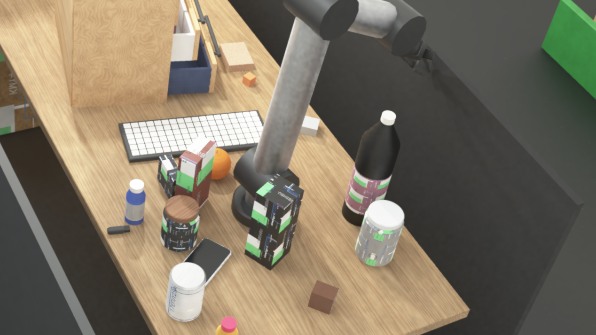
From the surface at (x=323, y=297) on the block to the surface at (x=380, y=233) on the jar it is 0.6 ft.
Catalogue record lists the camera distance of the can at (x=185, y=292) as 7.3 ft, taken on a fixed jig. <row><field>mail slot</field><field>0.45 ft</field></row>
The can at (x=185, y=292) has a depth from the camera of 7.3 ft.
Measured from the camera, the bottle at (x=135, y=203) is 8 ft away.
